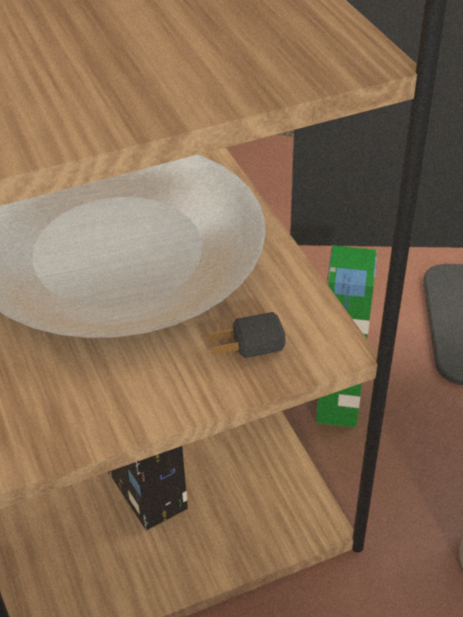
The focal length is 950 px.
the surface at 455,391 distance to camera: 90.9 centimeters
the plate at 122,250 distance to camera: 70.8 centimeters
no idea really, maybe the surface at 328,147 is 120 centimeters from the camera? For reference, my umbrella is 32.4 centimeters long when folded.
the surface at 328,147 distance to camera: 82.3 centimeters
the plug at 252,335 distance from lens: 62.2 centimeters
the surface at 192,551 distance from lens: 77.3 centimeters
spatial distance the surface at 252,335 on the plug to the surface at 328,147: 26.6 centimeters
